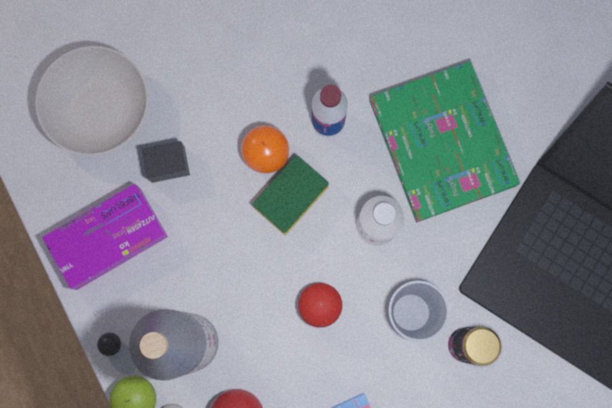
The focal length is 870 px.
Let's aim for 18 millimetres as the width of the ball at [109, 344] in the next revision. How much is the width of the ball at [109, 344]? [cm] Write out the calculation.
Depth ≈ 127.5 cm
Edge pixels: (97, 344), (120, 344)
Size in the image = 120 - 97 = 23 px
Physical size = depth × size in the image / focal length = 127.5 × 23 / 870 = 3.4 cm
